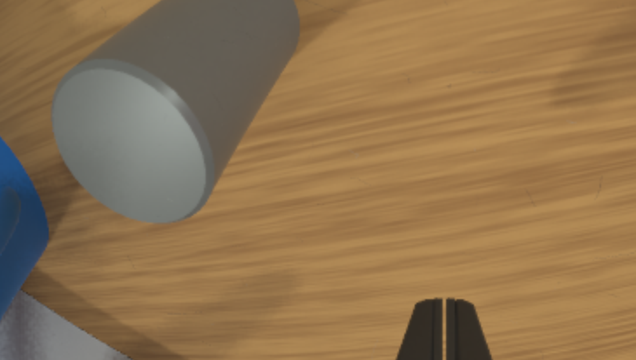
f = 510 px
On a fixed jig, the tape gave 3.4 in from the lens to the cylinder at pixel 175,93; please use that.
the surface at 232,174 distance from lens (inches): 7.3
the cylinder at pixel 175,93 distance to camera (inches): 3.4
